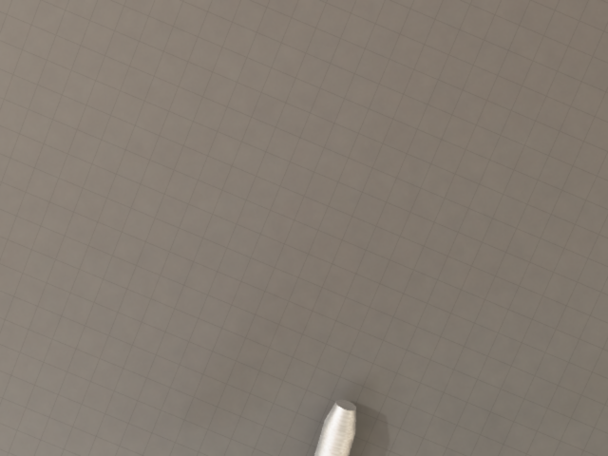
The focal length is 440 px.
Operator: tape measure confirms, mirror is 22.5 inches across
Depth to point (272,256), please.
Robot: 5.5 inches.
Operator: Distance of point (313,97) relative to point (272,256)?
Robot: 2 inches.
